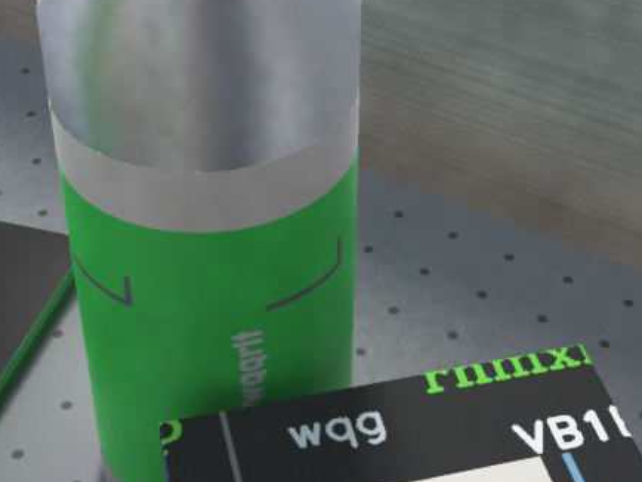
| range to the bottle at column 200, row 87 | 251 millimetres |
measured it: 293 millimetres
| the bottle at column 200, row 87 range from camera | 293 millimetres |
